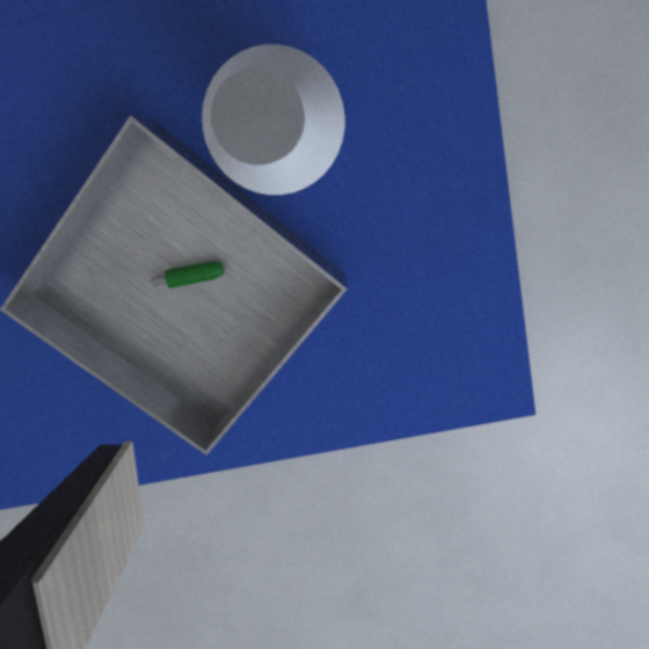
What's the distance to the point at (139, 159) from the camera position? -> 370 mm
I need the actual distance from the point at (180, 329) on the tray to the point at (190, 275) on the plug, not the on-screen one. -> 43 mm
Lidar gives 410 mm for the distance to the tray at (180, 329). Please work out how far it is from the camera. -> 410 mm
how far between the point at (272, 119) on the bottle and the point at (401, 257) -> 207 mm
